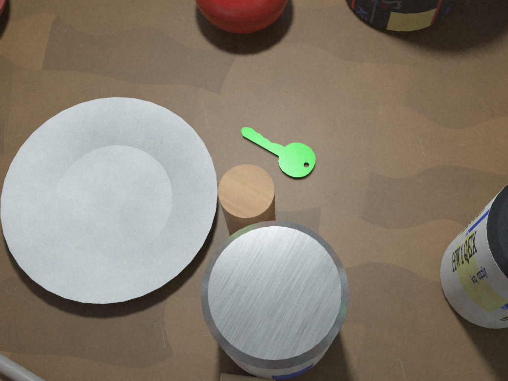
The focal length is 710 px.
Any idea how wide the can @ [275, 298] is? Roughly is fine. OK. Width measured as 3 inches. 3 inches
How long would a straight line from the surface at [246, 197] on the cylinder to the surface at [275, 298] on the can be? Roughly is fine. approximately 3 inches
